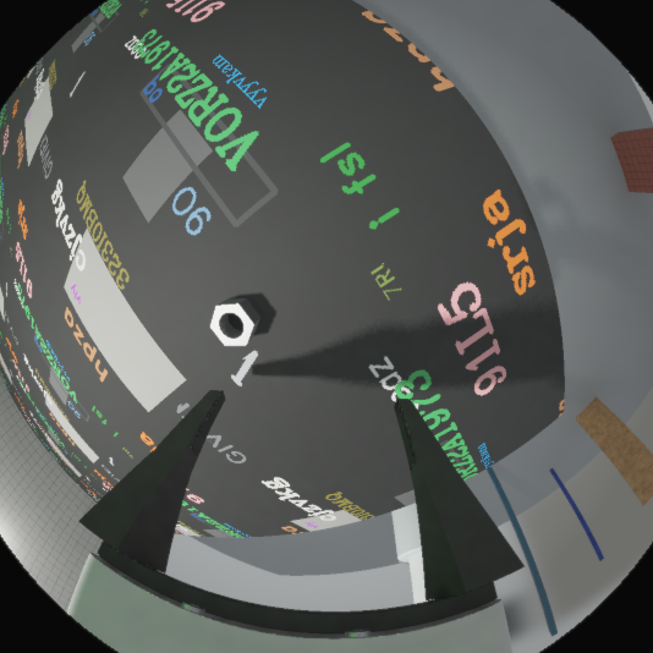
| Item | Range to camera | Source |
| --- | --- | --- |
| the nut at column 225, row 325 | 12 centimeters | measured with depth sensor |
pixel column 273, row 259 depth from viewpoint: 11.2 centimeters.
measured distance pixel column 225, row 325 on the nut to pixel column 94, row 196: 14.4 centimeters.
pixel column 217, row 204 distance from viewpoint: 10.2 centimeters.
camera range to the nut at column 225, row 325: 12 centimeters.
